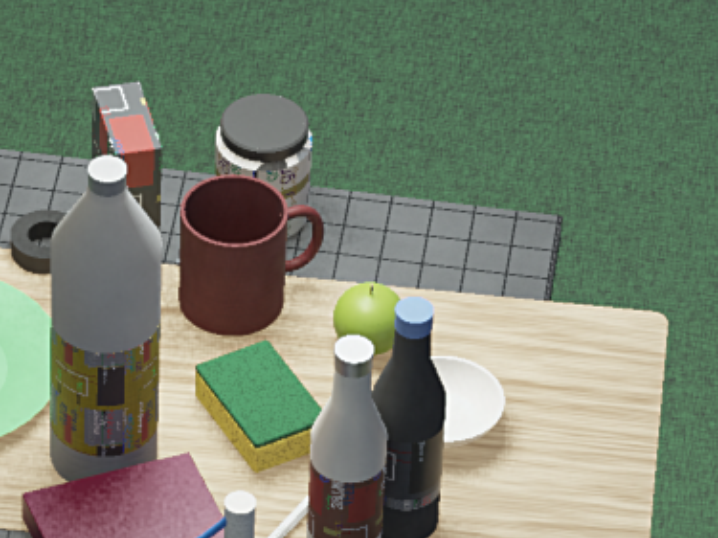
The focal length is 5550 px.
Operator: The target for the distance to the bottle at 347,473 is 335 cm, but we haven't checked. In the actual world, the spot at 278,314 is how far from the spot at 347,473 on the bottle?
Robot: Roughly 34 cm
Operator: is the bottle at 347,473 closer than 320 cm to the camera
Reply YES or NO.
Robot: NO
